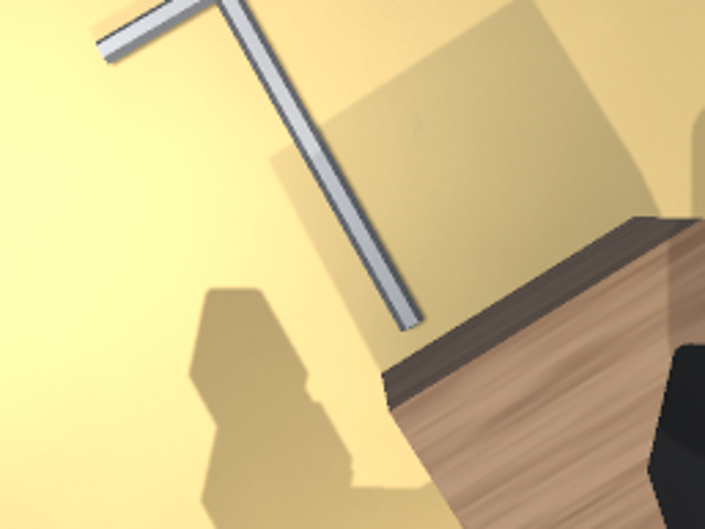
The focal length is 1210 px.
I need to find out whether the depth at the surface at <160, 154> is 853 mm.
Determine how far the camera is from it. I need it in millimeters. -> ~217 mm.
